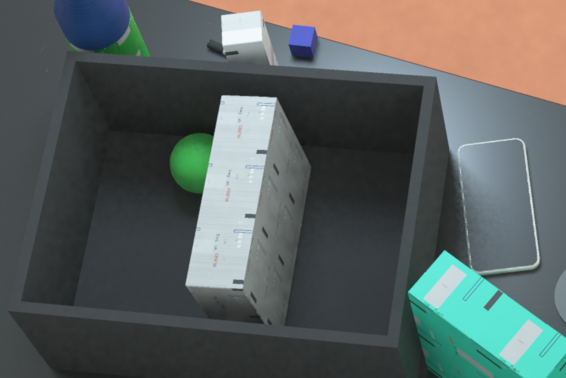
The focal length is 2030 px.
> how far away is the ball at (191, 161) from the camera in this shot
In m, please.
2.22 m
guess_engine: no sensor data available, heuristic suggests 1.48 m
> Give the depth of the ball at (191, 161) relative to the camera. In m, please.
2.22 m
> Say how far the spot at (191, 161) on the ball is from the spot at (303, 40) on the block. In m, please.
0.21 m
